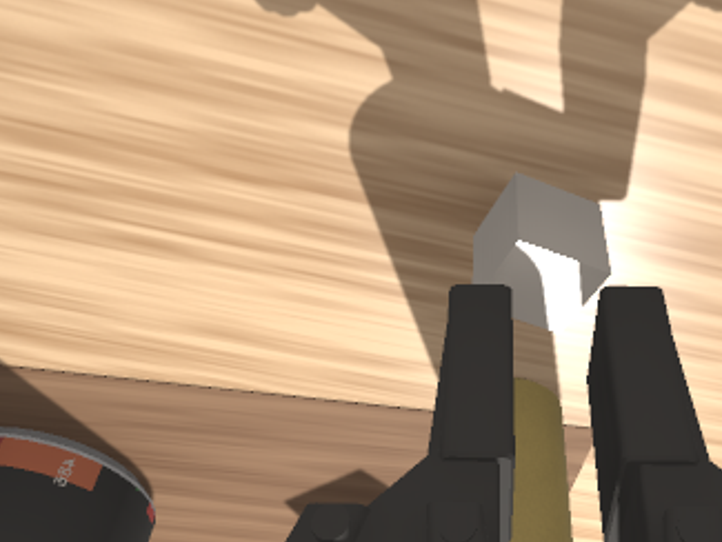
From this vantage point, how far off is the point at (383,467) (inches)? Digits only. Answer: 8.2
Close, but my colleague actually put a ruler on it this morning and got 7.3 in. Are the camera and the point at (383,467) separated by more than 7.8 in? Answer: no
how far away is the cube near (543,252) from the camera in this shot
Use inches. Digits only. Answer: 4.2
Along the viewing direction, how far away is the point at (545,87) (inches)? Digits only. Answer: 4.1
